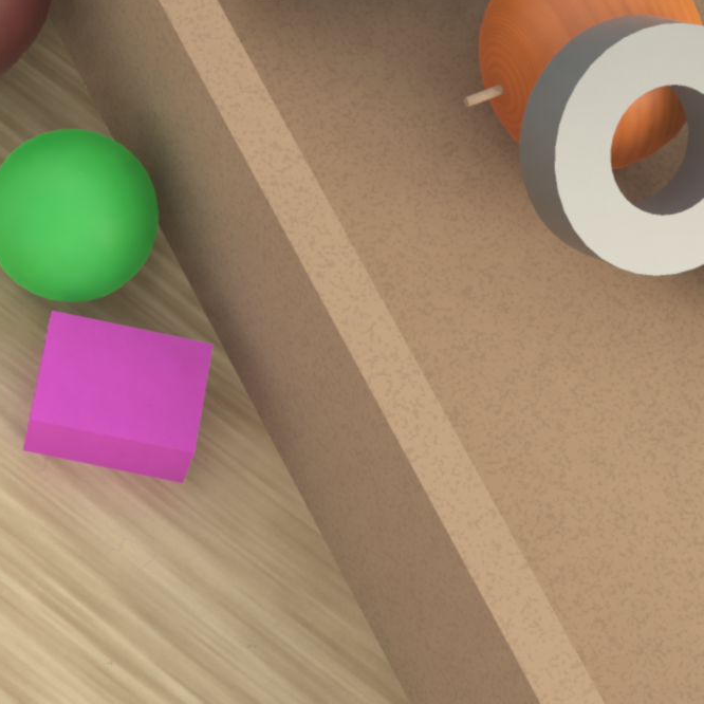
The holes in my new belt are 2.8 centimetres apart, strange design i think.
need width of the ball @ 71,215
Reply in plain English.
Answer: Approximately 4.2 centimetres.
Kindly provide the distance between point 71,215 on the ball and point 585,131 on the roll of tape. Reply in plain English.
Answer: Estimated: 12.4 centimetres.
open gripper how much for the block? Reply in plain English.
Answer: Maybe 4 centimetres.
